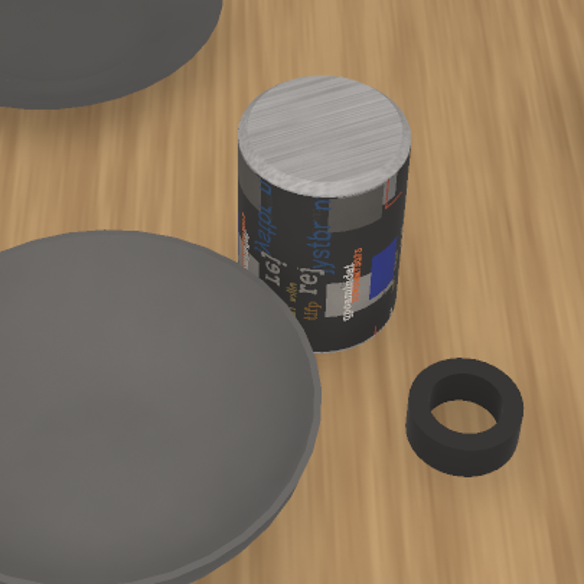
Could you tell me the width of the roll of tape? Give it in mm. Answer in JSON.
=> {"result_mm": 49}
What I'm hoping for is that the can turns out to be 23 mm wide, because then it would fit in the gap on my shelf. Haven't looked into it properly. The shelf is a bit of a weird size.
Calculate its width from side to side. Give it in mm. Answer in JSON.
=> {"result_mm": 71}
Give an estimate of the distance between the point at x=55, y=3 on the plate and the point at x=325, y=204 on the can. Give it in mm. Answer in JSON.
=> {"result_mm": 302}
